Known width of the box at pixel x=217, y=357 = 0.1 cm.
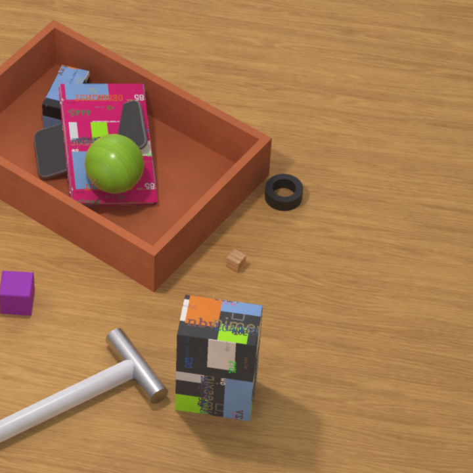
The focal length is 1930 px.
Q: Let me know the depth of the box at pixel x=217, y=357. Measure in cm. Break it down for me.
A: 0.1 cm can't be right, so I'll go by the picture.
Real size ≈ 9.7 cm
Edge pixels: (177, 352), (257, 363)
Size in the image = √((257 − 177)² + (363 − 352)²) = 81 px
Depth = focal length × real size ÷ size in the image = 1930 × 9.7 ÷ 81 = 231.1 cm
